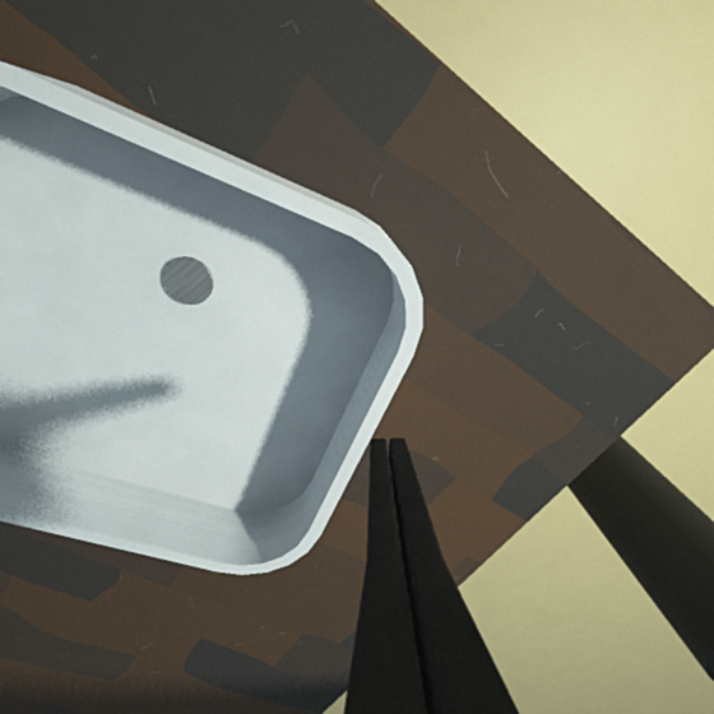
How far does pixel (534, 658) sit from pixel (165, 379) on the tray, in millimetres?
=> 1857 mm
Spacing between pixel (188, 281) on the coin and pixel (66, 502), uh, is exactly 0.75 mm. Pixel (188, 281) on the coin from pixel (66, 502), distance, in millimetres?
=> That 0.75 mm doesn't fit this picture. I'd estimate 131 mm.
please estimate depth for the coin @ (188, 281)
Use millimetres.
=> 195 mm
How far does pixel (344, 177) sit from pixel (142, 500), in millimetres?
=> 201 mm
